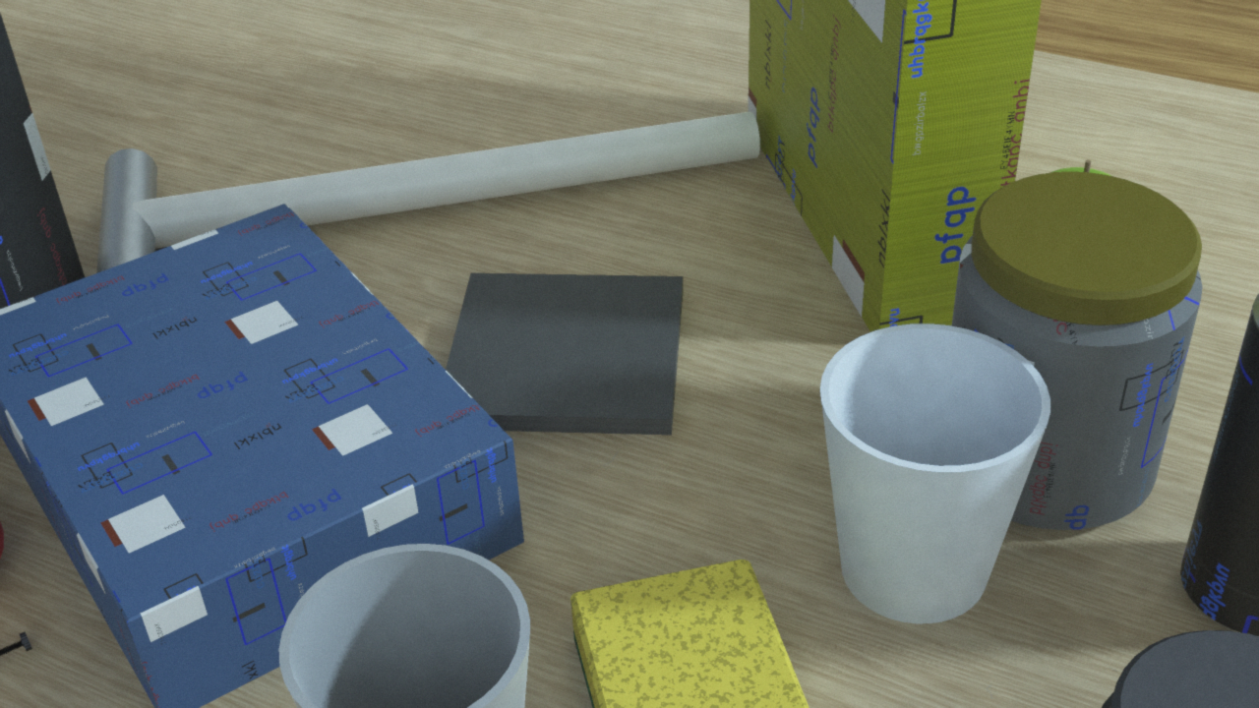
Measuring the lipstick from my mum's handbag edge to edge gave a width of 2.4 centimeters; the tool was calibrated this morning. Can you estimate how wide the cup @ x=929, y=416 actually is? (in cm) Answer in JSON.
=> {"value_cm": 7.1}
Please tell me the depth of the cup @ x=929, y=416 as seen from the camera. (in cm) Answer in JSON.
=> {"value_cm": 59.2}
